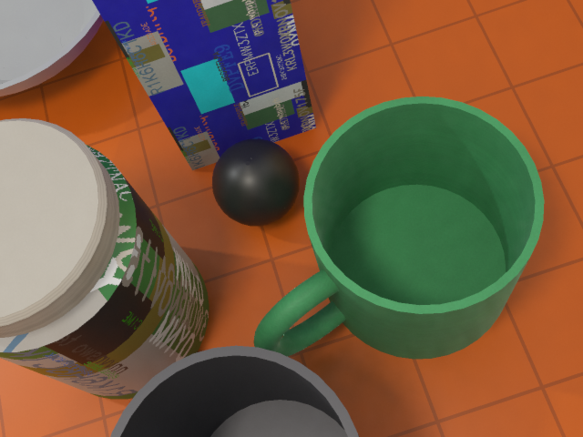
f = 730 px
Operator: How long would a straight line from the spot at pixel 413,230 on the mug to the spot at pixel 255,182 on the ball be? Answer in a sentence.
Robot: The segment joining the spot at pixel 413,230 on the mug and the spot at pixel 255,182 on the ball has a length of 0.076 m.
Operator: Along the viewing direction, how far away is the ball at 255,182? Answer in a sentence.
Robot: The ball at 255,182 has a depth from the camera of 0.311 m.
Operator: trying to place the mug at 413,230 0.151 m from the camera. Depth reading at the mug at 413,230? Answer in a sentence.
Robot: Seen from the camera, the mug at 413,230 lies at a depth of 0.33 m.
